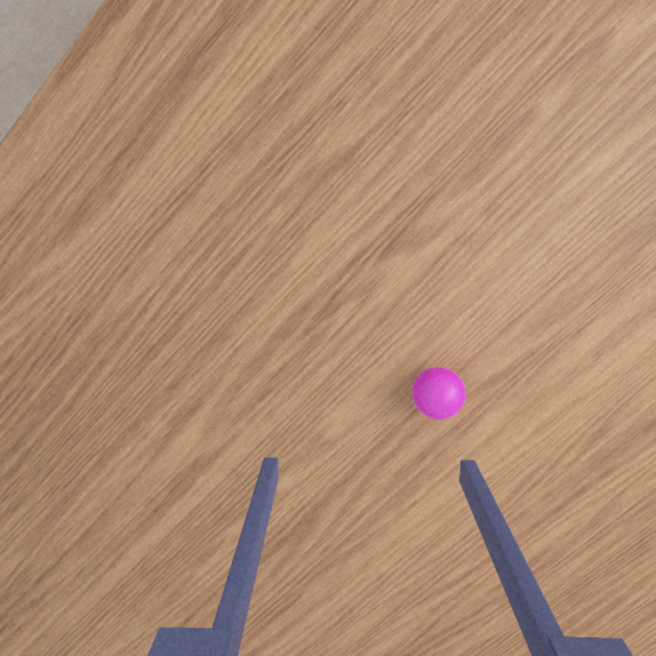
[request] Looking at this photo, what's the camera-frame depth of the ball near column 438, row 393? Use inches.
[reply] 10
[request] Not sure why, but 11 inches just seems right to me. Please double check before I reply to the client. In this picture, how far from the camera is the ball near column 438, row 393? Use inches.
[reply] 10
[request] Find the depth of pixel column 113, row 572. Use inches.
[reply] 12
